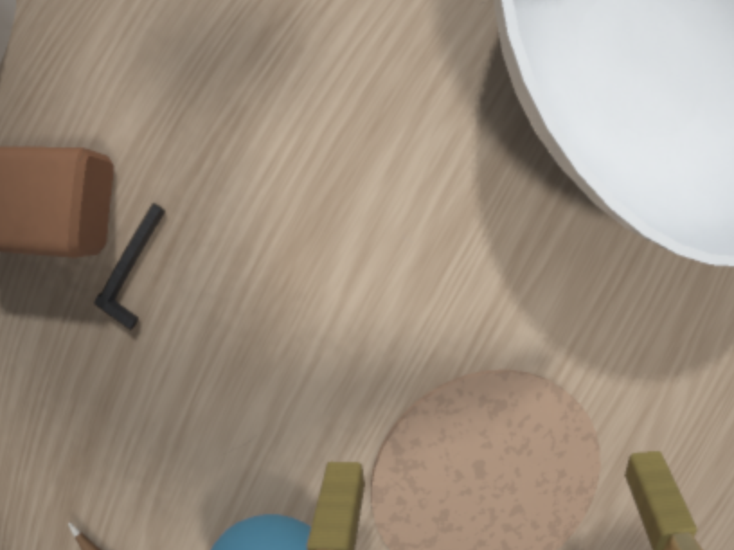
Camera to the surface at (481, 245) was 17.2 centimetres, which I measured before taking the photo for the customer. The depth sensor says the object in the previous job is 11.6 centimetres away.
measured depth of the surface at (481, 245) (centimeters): 17.2
